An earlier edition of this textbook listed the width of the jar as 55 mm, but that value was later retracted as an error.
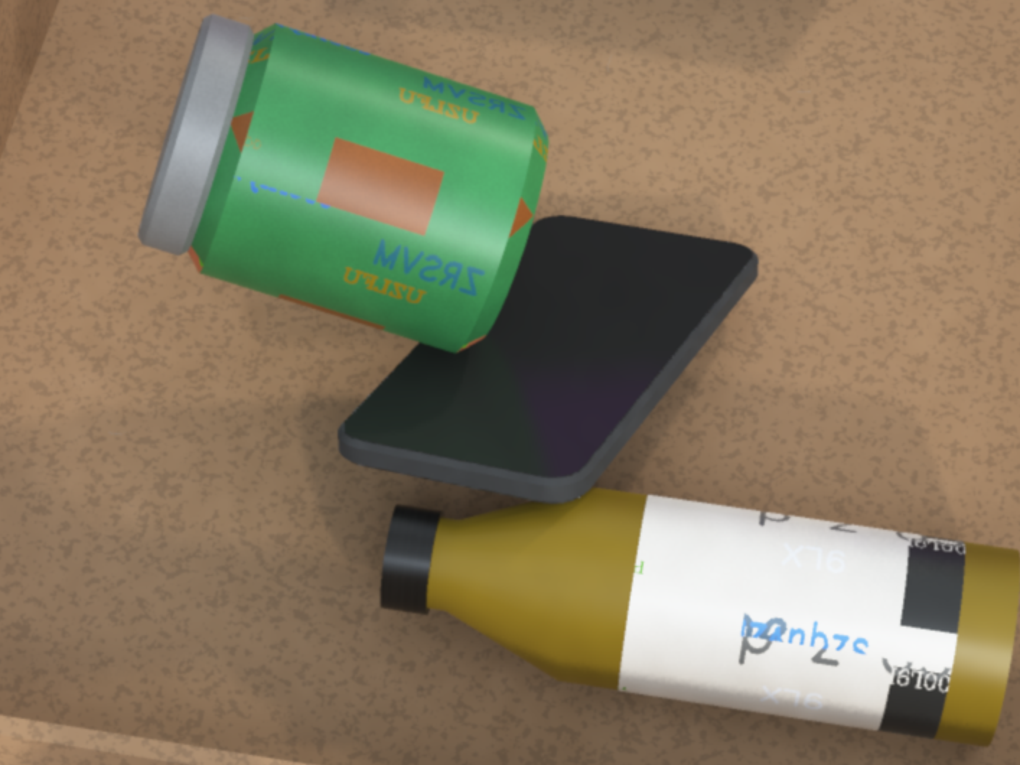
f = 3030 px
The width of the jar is 73 mm.
